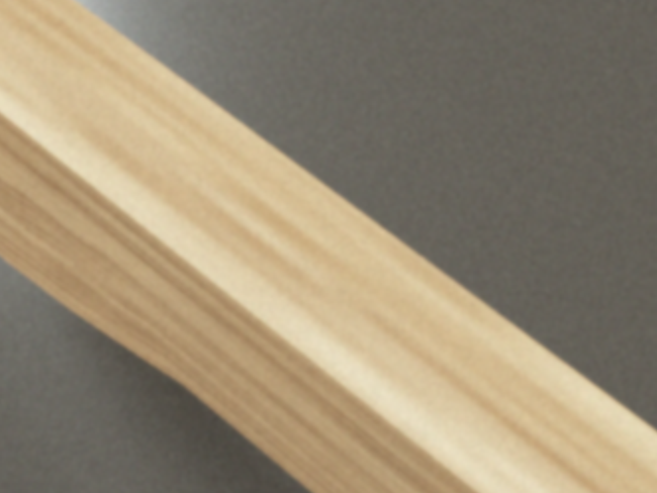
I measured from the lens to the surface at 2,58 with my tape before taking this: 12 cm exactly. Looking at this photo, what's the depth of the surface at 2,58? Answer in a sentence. That's 12 cm.
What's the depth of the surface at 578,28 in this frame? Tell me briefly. 37 cm.
